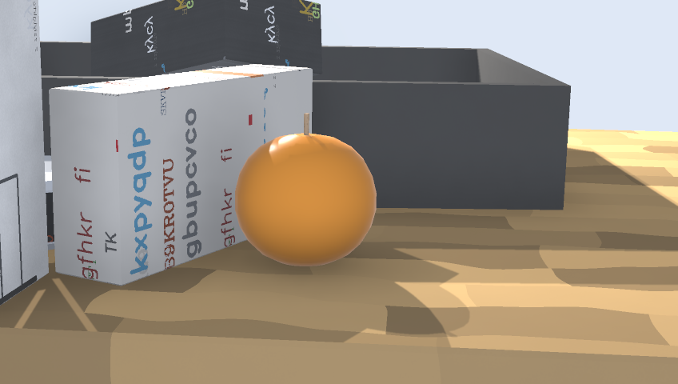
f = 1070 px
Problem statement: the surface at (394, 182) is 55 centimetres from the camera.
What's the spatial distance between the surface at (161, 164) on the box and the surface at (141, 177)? Straight line: 1.2 centimetres.
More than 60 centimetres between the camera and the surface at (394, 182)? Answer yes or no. no
